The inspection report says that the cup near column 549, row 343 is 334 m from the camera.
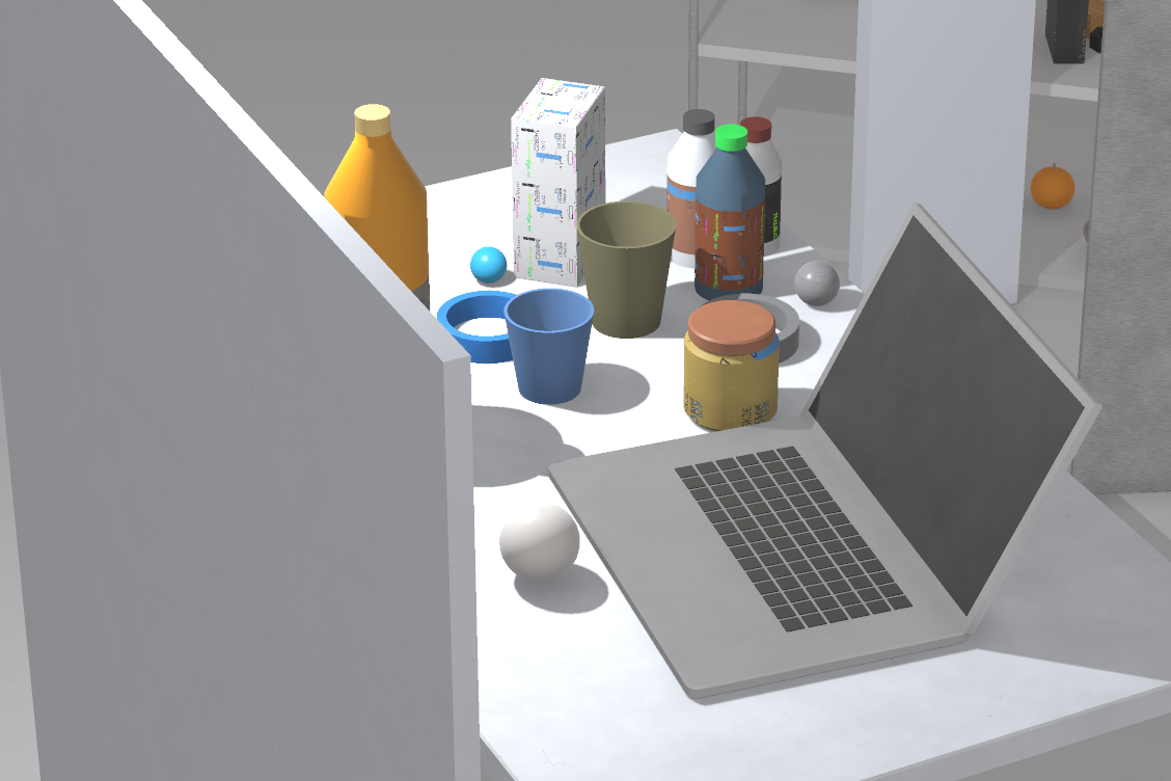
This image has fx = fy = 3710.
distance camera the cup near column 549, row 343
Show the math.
334 m can't be right, so I'll go by the picture.
Physical span ≈ 10.6 cm
Edge pixels: (545, 288), (561, 402)
Span in the image = √((561 − 545)² + (402 − 288)²) = 115 px
Distance = focal length × physical span / span in the image = 3710 × 10.6 / 115 = 342.0 cm
